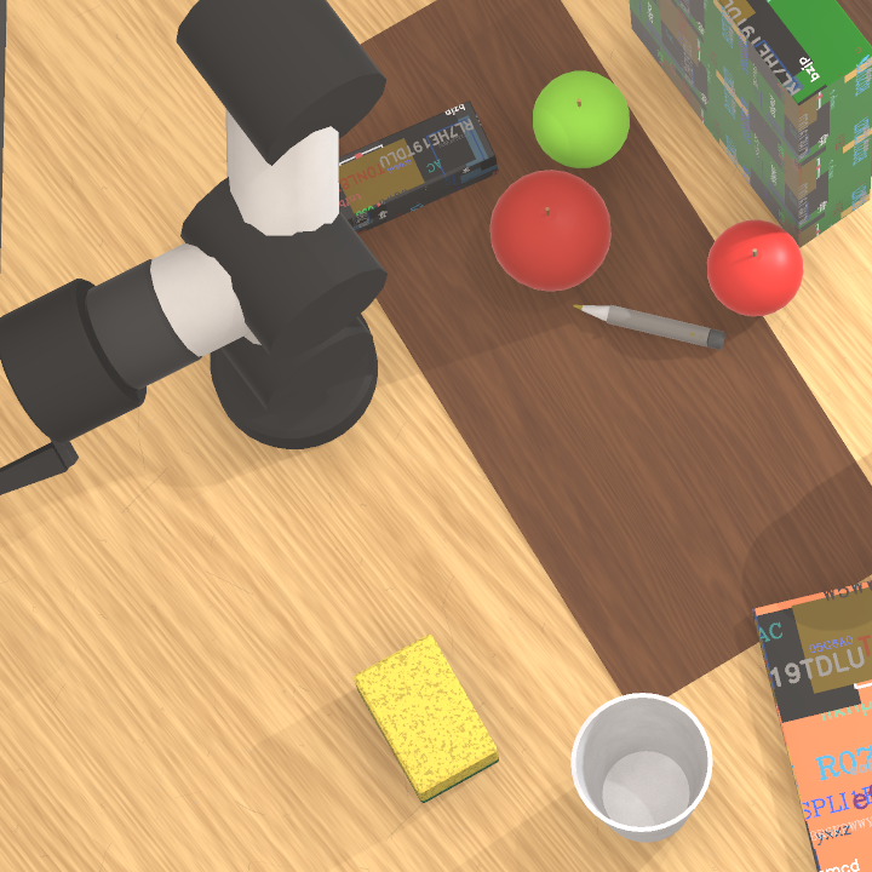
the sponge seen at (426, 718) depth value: 347 centimetres
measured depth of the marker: 356 centimetres
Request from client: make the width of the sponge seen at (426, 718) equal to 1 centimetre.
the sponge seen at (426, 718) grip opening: 6 centimetres
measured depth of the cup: 349 centimetres
